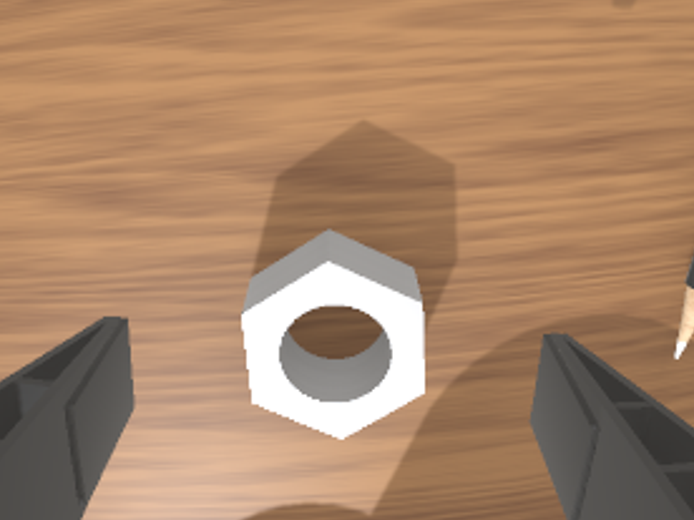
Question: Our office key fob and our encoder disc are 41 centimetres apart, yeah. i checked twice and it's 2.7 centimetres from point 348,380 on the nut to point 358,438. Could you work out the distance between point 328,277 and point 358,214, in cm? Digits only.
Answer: 2.3

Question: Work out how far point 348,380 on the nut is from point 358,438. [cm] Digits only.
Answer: 2.7

